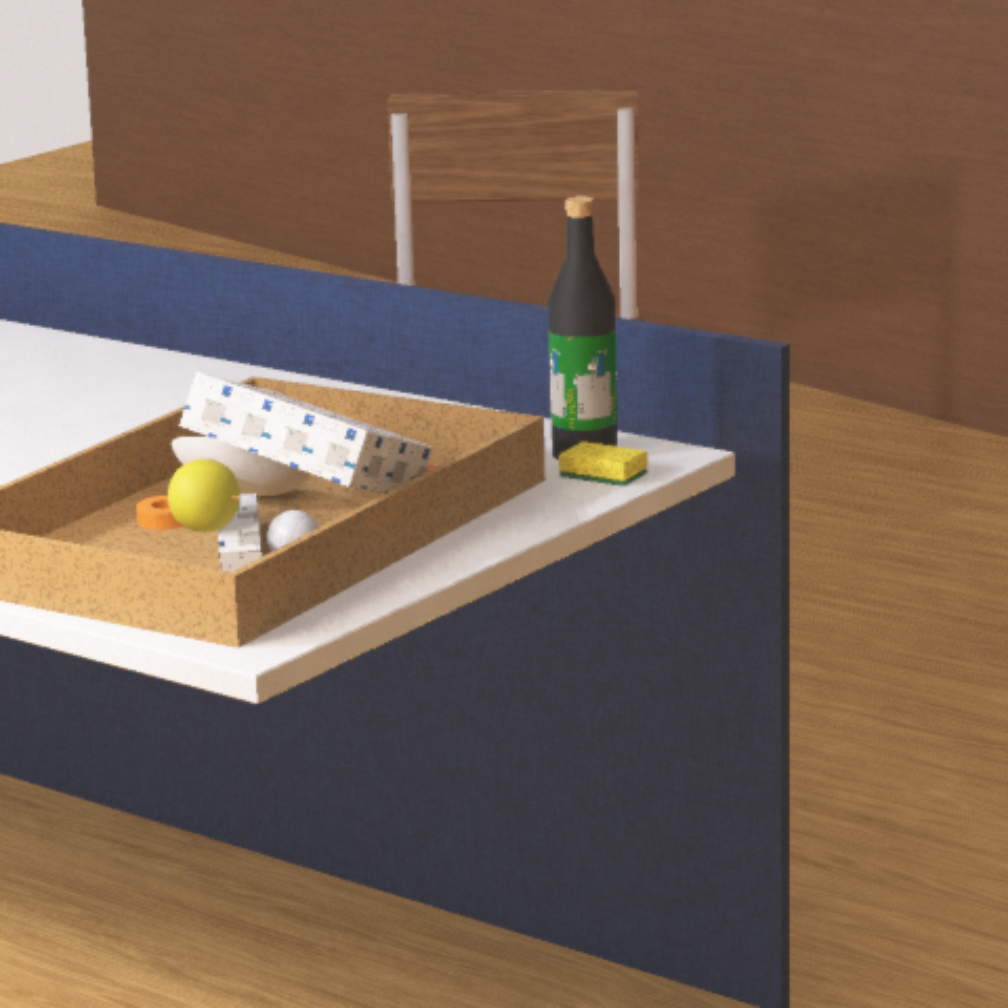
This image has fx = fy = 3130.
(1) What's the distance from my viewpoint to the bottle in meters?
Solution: 3.55
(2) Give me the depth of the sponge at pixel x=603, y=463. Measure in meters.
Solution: 3.51
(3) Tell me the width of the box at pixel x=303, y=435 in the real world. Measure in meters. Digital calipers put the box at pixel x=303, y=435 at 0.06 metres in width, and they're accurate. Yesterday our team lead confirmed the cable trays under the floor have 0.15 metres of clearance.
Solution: 0.06
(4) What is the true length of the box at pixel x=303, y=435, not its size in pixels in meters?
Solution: 0.24
